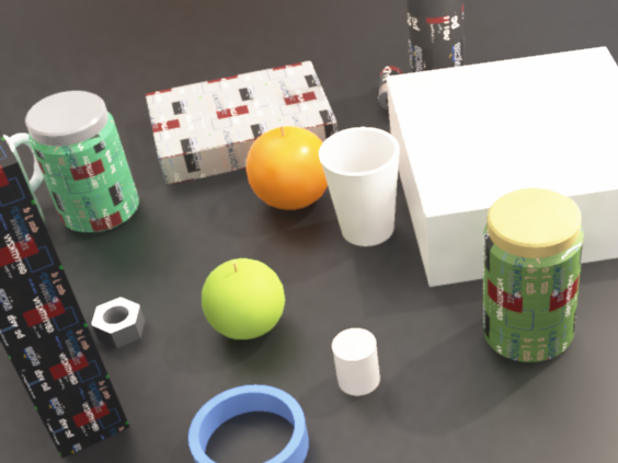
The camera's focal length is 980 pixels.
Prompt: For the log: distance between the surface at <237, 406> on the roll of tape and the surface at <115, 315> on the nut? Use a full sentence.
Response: The straight-line distance between the surface at <237, 406> on the roll of tape and the surface at <115, 315> on the nut is 169 mm.

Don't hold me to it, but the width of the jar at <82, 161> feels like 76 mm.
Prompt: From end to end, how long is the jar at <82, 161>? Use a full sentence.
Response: The true length of the jar at <82, 161>, not its pixel size, is 136 mm.

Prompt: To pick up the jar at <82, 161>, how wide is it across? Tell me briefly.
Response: Width-wise, the jar at <82, 161> comes in at 78 mm.

